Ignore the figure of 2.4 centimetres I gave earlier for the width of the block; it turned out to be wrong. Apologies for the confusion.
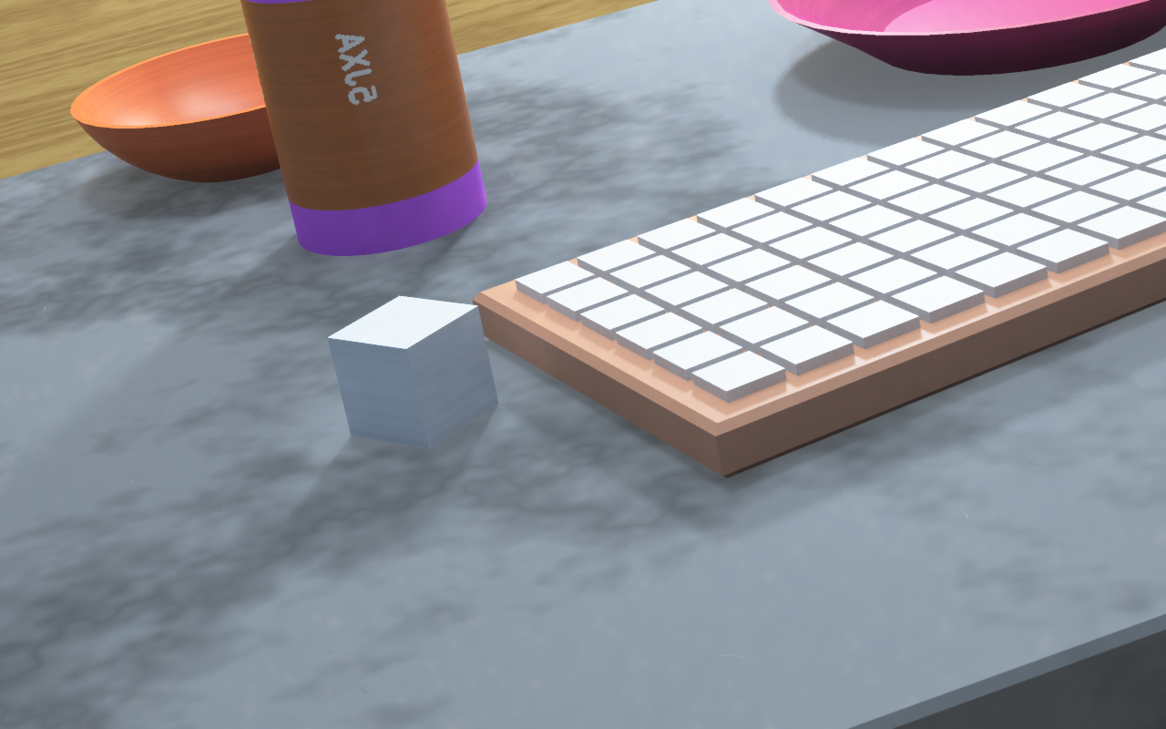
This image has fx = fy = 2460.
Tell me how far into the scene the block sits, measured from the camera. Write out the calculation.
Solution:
Real size ≈ 3.8 cm
Opposite edges: (340, 390), (488, 354)
Size in the image = √((488 - 340)² + (390 - 354)²) = 152 px
Depth = focal length · real size / size in the image = 2460 · 3.8 / 152 = 61.5 cm
